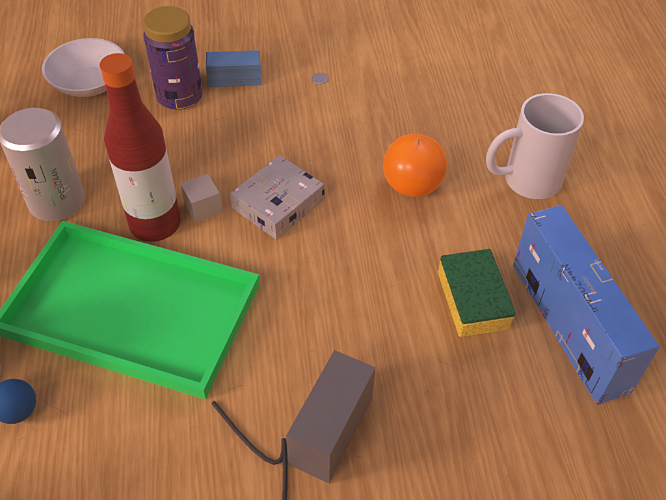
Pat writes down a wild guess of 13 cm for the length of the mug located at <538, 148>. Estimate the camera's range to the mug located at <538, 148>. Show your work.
Real size ≈ 12.1 cm
Edges: (517, 192), (549, 93)
Size in the image = sqrt((549 - 517)^2 + (192 - 93)^2) = 104 px
Focal length ≈ 820 px
Depth = focal length * real size / size in the image = 820 * 12.1 / 104 = 95.4 cm
